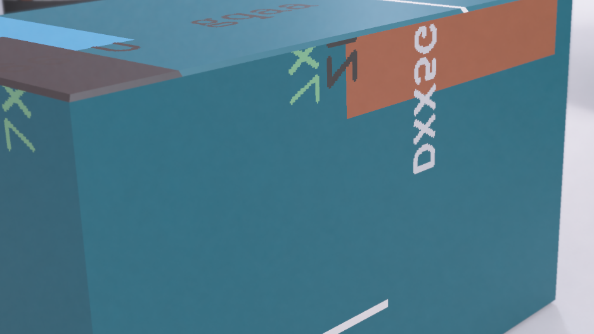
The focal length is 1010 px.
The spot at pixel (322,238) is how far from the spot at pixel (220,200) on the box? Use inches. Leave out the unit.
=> 1
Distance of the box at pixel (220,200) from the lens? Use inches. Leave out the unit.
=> 6.1
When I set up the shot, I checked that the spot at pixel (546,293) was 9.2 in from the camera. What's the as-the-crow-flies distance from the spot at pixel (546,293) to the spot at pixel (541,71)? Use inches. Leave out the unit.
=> 2.1
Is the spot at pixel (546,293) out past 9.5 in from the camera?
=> no
